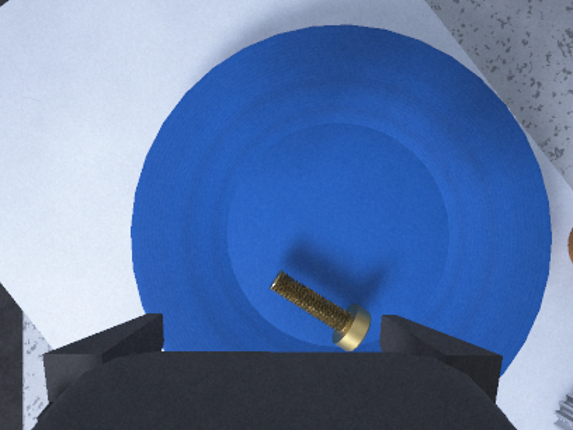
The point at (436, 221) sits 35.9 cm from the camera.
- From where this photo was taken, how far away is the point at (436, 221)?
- 35.9 cm
